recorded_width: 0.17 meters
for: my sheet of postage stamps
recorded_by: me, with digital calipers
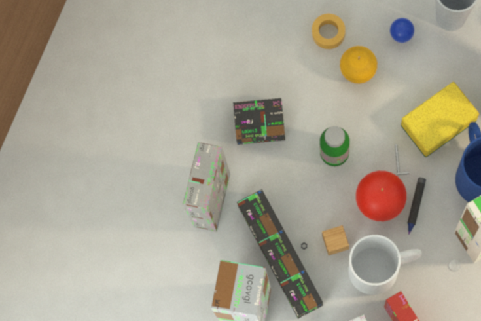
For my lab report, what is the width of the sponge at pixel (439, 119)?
0.07 meters
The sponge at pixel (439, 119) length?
0.11 meters
